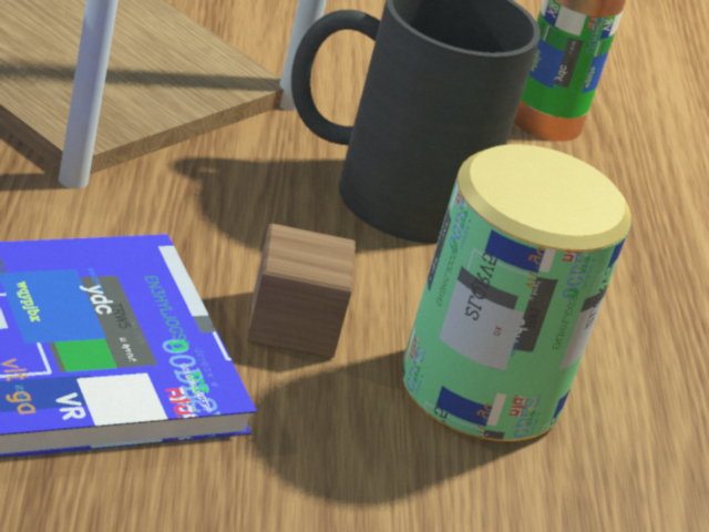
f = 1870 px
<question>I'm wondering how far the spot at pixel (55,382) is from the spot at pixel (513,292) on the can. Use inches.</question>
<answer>7.4in</answer>
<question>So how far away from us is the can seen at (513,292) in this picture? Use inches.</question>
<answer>29.8in</answer>
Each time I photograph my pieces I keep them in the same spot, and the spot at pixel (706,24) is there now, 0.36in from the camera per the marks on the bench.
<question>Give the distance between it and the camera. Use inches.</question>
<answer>I think there's been a mix-up: it looks like 47.3in, not 0.36in.</answer>
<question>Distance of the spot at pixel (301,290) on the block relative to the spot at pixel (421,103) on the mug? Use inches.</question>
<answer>4.9in</answer>
